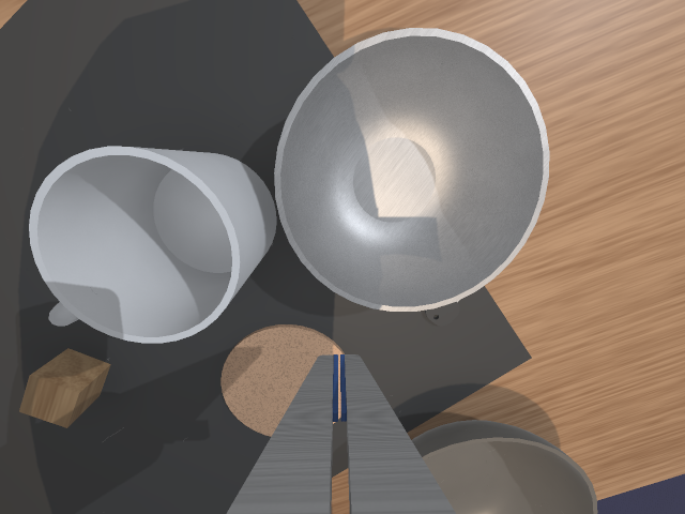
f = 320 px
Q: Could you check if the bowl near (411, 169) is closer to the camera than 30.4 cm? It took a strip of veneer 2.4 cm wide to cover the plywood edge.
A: yes
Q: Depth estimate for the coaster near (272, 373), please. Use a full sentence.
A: Measured from the camera, the coaster near (272, 373) is 23.9 cm away.
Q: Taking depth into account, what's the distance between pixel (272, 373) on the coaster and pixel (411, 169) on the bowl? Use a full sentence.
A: The vector from pixel (272, 373) on the coaster to pixel (411, 169) on the bowl has a length of 17.5 cm.
